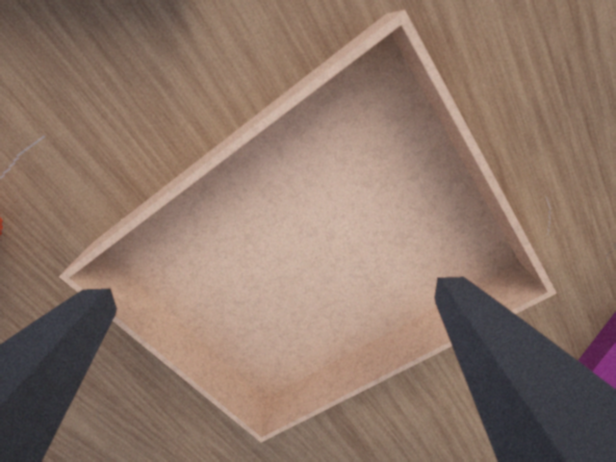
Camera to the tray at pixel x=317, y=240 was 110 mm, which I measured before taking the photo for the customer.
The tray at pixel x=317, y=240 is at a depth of 110 mm.
